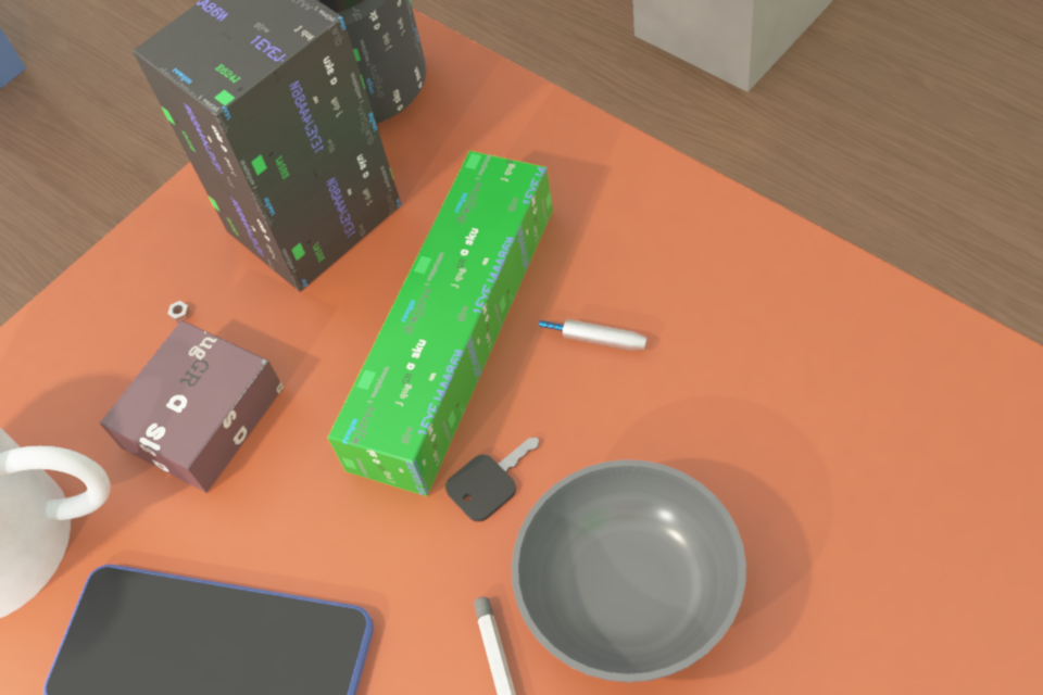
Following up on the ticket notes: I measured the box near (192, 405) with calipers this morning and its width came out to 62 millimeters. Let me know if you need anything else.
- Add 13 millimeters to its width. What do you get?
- 75 millimeters
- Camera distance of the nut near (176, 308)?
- 658 millimeters
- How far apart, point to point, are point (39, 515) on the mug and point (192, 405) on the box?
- 85 millimeters
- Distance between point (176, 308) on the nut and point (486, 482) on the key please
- 204 millimeters
